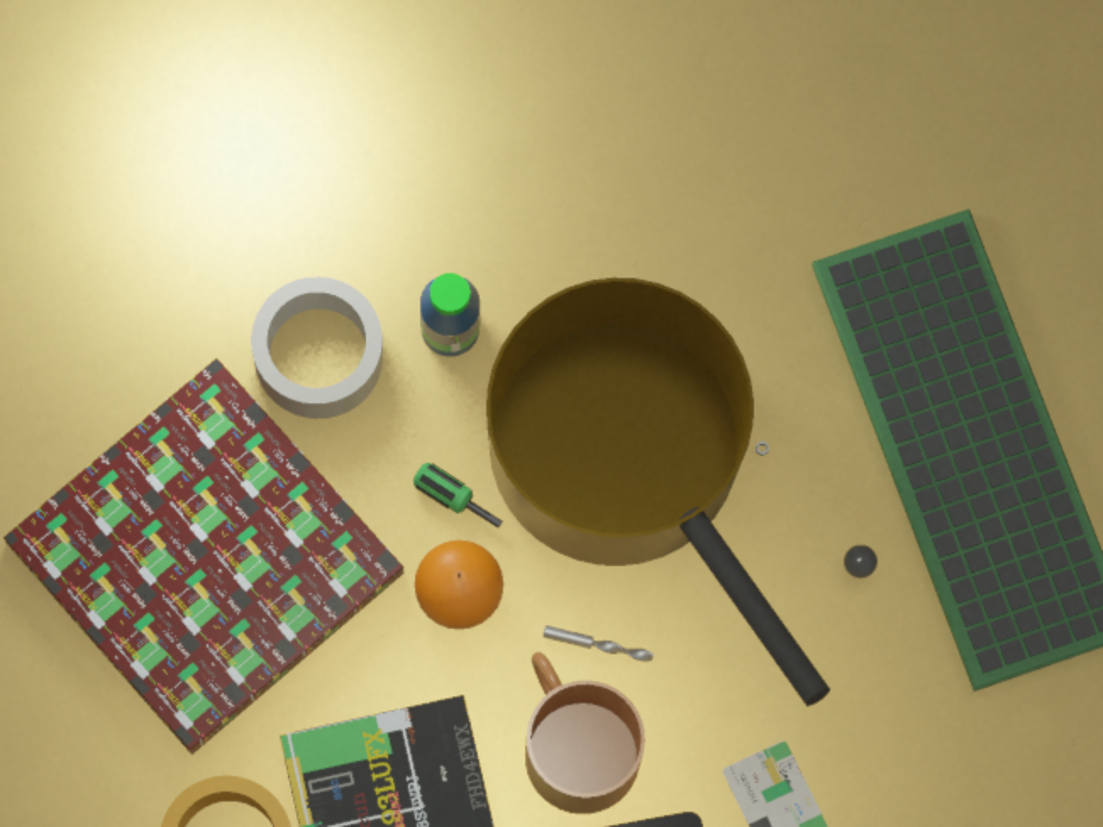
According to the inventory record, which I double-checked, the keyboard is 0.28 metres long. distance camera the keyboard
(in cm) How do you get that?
Physical size: about 28.0 cm, as given
Edge pixels: (891, 235), (1054, 663)
Size in pixels = sqrt((1054 - 891)^2 + (663 - 235)^2) = 458 px
Focal length: about 4120 px
Distance from the camera = focal length * physical size / size in pixels = 4120 * 28.0 / 458 = 251.9 cm
